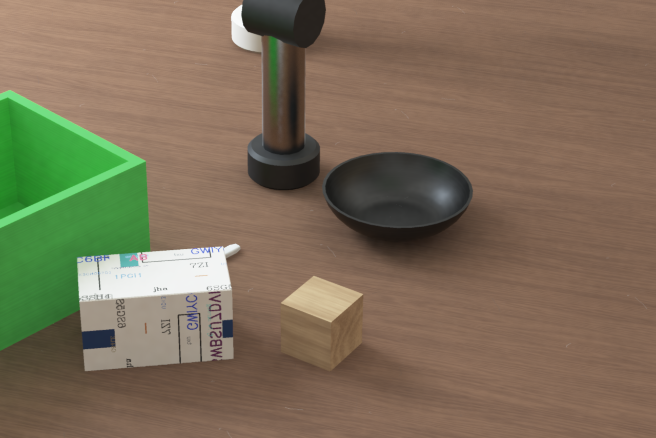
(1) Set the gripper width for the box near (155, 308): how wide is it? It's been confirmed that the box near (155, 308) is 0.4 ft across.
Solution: 0.4 ft.
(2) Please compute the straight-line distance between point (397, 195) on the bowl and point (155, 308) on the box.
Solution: 1.1 ft.
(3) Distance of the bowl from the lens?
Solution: 5.2 ft.
